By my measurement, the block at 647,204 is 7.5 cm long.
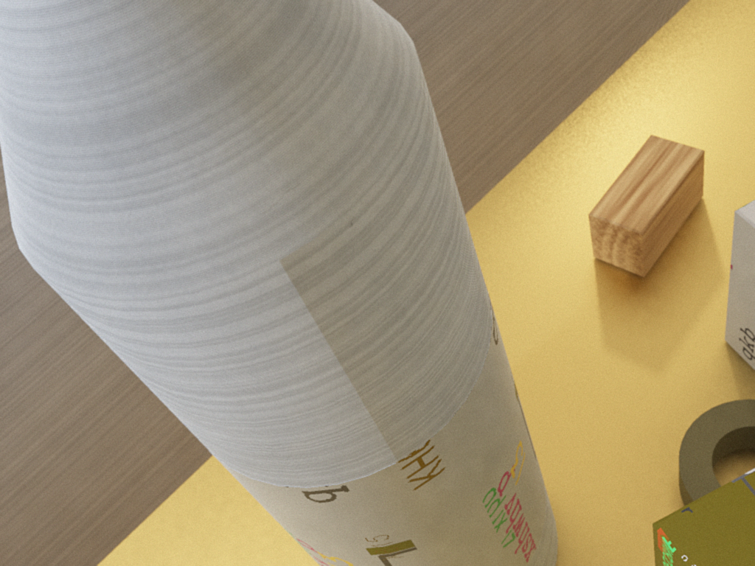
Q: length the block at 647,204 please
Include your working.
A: Real span = 7.5 cm (as stated)
Answer: 7.5 cm
